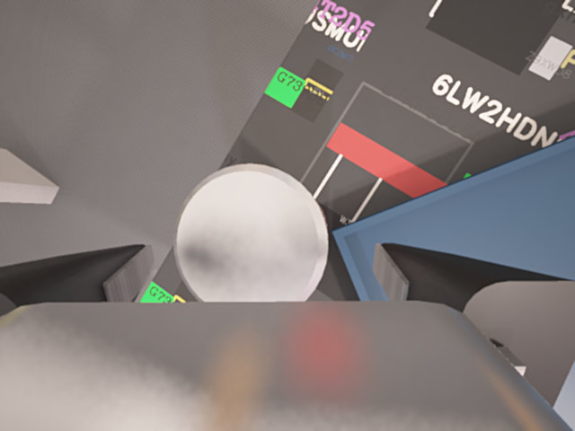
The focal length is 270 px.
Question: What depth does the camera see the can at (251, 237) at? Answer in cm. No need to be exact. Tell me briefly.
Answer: 12 cm.

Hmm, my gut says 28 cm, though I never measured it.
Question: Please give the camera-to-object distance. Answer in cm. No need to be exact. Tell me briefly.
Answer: Maybe 12 cm.

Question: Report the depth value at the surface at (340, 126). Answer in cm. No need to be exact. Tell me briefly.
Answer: Somewhere near 22 cm.

